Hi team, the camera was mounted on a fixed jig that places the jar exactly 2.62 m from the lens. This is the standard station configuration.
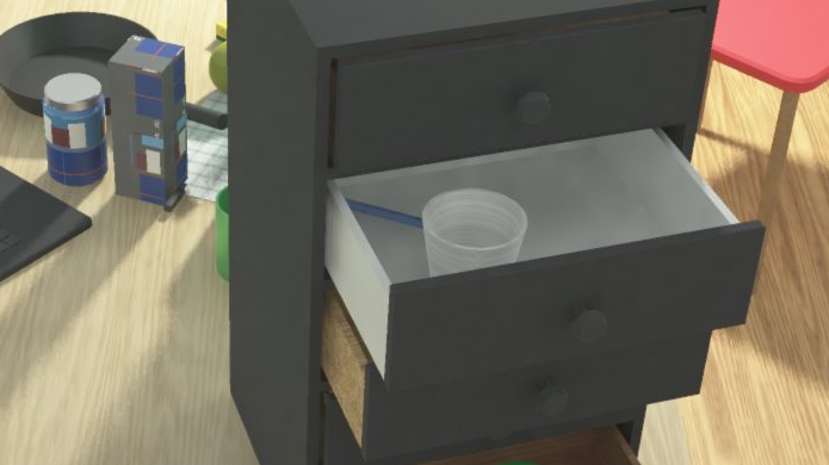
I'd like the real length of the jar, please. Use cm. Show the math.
Depth = 262.0 cm (given)
Edge pixels: (71, 73), (78, 186)
Span in pixels = √((78 - 71)² + (186 - 73)²) = 113 px
Focal length ≈ 1780 px
Actual span = depth × span in pixels / focal length = 262.0 × 113 / 1780 = 16.6 cm
